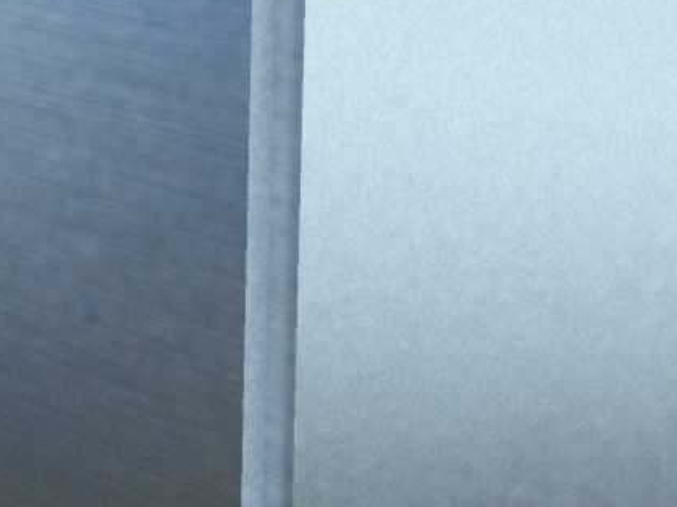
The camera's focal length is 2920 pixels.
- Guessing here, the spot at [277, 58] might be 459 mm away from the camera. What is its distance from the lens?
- That's 356 mm.
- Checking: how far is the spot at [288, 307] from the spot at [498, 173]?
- ~36 mm
